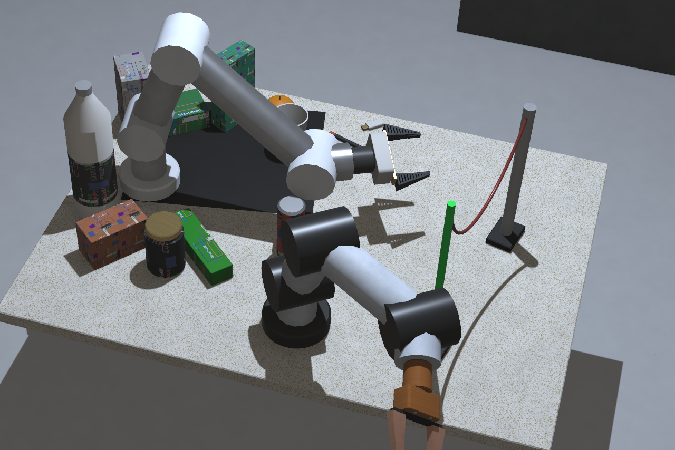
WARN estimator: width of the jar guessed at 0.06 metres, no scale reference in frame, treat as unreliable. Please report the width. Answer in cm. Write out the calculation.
Depth ≈ 250.0 cm
Endpoints: (145, 246), (184, 243)
Size in the image = sqrt((184 - 145)^2 + (246 - 243)^2) = 39 px
Focal length ≈ 1340 px
Physical size = depth * size in the image / focal length = 250.0 * 39 / 1340 = 7.3 cm
